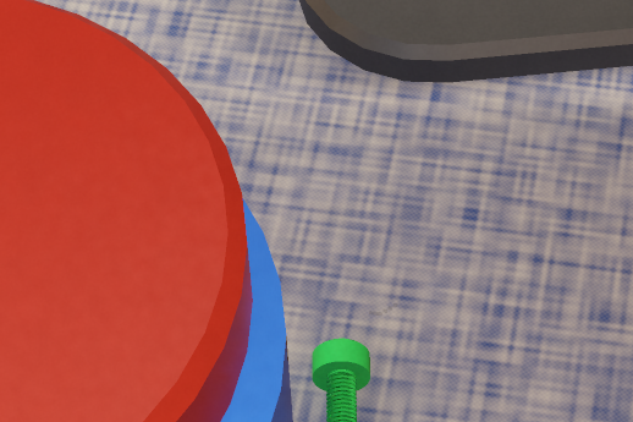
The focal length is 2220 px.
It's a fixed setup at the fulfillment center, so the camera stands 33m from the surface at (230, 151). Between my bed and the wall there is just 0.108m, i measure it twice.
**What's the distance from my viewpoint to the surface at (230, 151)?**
Roughly 0.398m. The 33m figure must have the wrong number or unit.

